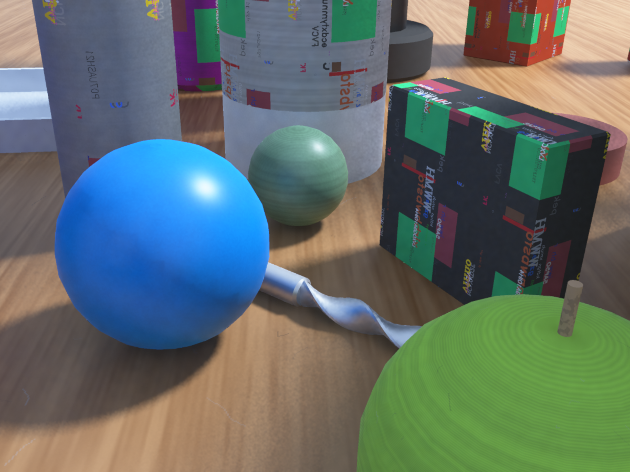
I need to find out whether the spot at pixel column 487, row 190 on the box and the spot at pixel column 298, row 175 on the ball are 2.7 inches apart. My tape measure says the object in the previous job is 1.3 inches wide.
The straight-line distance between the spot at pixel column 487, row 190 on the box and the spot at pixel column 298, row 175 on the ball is 3.3 inches.
